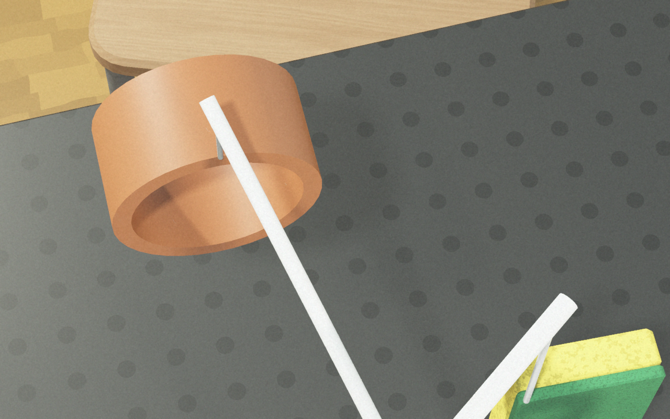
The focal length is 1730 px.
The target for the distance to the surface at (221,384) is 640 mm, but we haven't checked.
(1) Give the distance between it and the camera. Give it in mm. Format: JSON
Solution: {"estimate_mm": 1063}
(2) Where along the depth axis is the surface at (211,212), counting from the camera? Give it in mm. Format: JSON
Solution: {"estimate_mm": 788}
